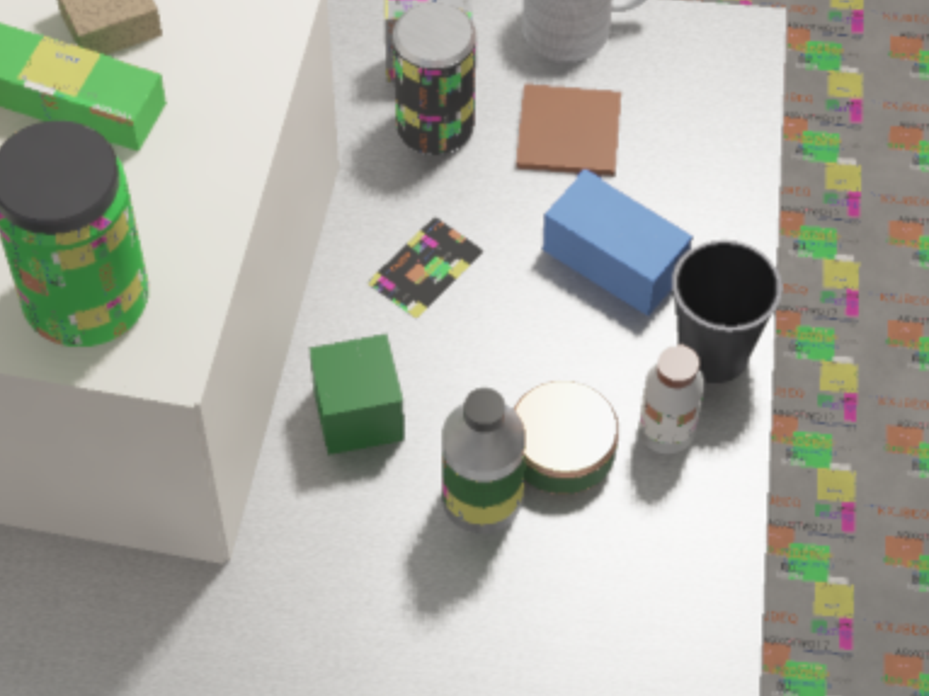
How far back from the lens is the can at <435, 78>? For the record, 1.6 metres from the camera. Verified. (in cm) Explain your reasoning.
Depth = 160.0 cm (your figure)
So the depth is 160.0 cm.
